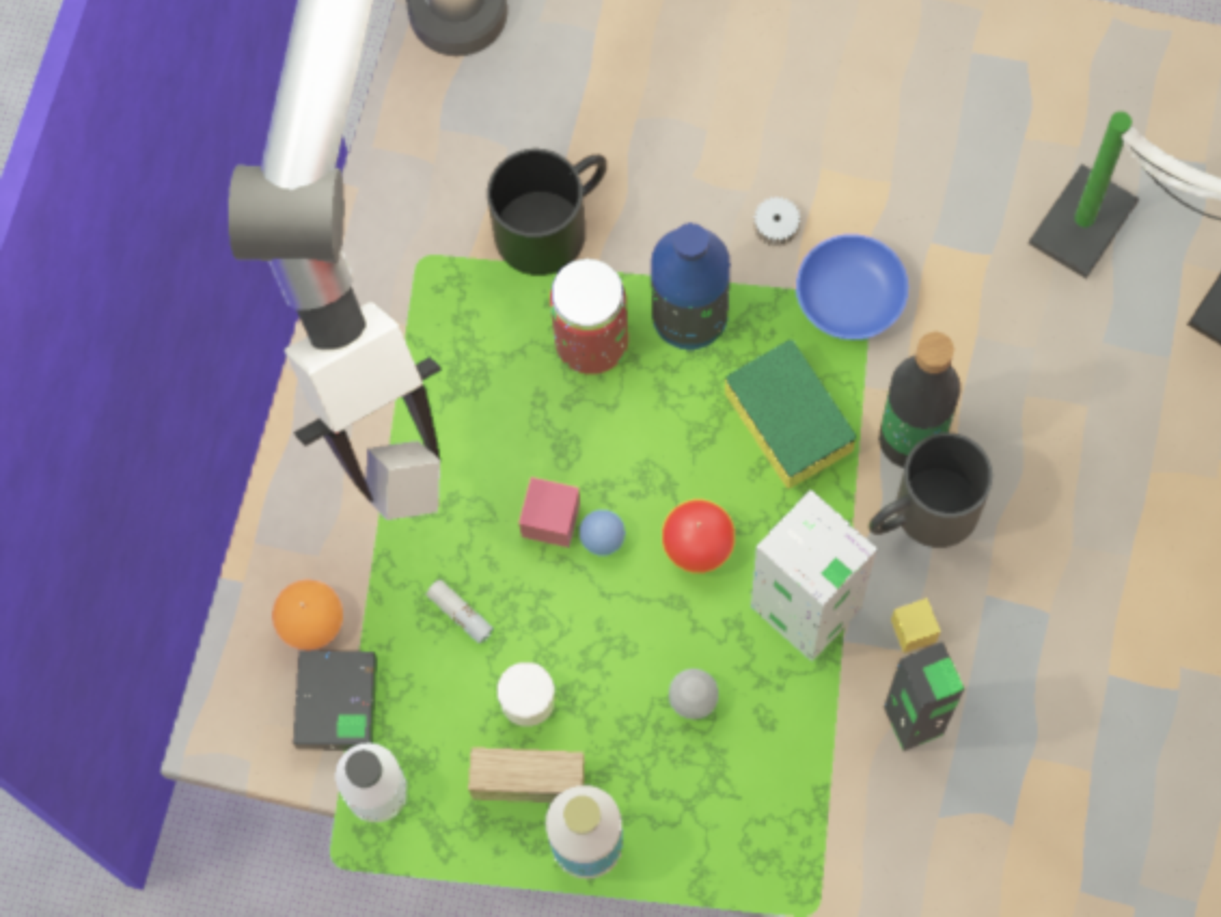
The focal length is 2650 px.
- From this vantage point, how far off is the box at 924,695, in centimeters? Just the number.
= 211
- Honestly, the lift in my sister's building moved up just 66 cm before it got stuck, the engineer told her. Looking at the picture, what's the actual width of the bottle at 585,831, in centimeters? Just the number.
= 6
